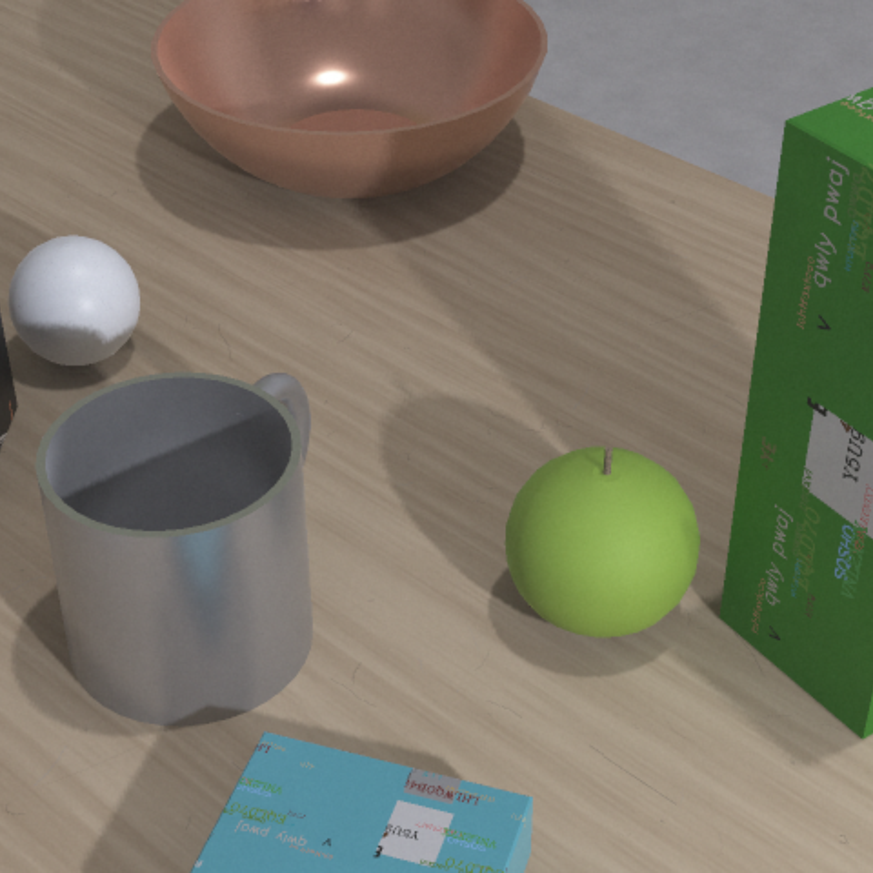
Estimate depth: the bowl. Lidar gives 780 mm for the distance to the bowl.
That's 780 mm.
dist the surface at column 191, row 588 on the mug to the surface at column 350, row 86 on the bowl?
It comes to 369 mm.
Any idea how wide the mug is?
68 mm
